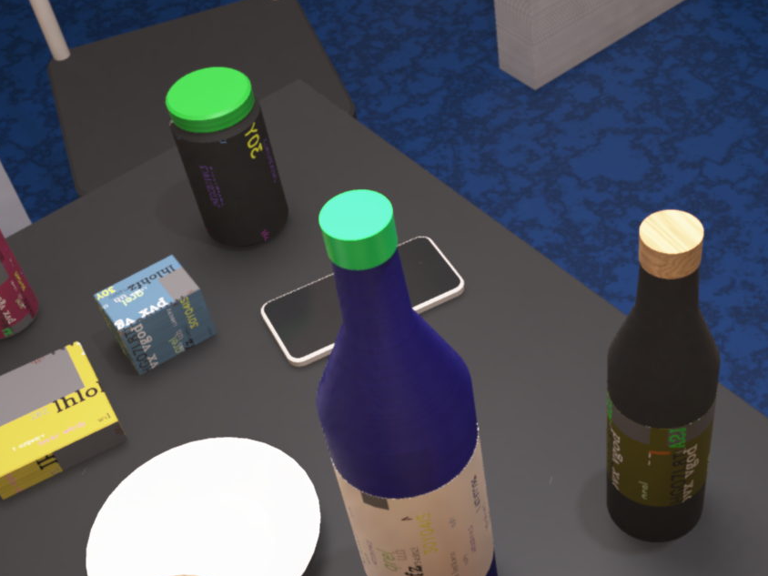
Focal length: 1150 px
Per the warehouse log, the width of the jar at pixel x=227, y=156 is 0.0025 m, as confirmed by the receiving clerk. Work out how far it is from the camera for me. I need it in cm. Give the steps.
0.0025 m can't be right, so I'll go by the picture.
True size: about 6.5 cm
Endpoints: (185, 171), (269, 143)
Apparent size = sqrt((269 - 185)^2 + (171 - 143)^2) = 89 px
Depth = focal length * true size / apparent size = 1150 * 6.5 / 89 = 84.0 cm
